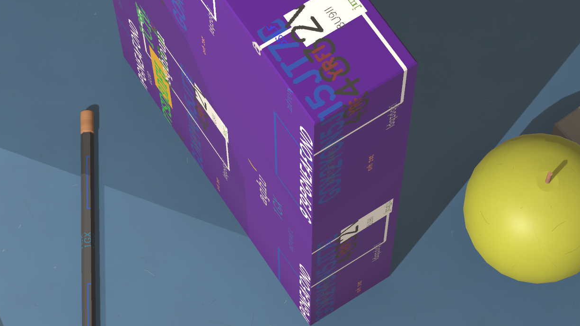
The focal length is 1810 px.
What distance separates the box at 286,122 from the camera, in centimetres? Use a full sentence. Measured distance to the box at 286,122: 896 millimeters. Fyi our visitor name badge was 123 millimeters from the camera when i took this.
Relative to the camera, the box at 286,122 sits at a depth of 89.6 cm.
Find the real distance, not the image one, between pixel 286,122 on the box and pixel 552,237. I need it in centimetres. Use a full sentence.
Between pixel 286,122 on the box and pixel 552,237, the distance is 24.2 cm.
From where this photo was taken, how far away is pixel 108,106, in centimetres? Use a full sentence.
The distance between the lens and pixel 108,106 is 118.6 cm.
